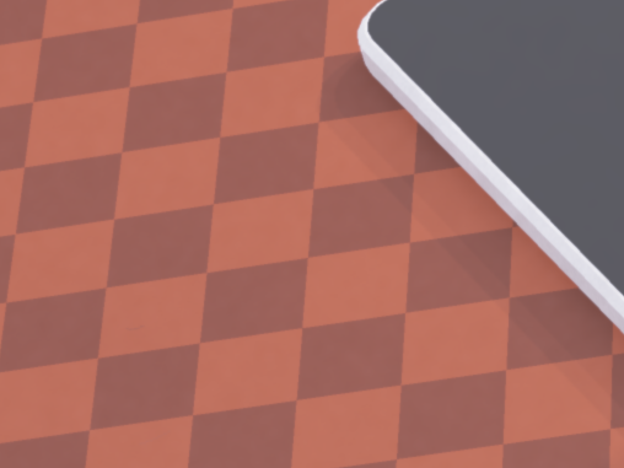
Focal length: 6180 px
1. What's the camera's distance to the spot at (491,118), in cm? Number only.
105.8
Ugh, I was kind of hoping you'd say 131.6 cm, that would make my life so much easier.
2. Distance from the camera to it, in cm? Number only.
105.8
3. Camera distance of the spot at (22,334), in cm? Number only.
105.9
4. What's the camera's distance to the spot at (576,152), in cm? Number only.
104.6
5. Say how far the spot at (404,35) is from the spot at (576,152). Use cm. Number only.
5
